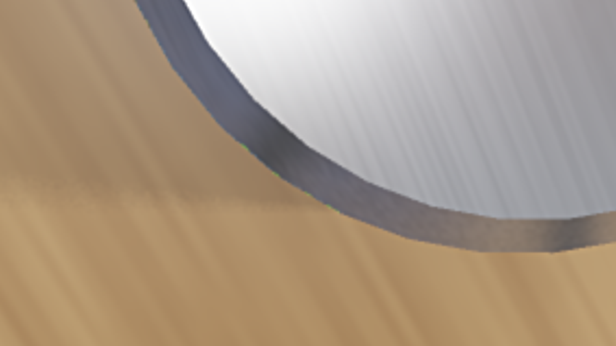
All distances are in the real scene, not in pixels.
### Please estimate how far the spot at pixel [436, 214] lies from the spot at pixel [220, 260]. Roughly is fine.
4 cm

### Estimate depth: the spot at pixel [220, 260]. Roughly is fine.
15 cm

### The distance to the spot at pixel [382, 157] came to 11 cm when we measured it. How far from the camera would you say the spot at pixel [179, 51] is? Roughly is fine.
11 cm

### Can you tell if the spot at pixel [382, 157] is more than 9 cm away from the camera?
yes

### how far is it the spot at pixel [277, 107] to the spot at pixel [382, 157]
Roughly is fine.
1 cm

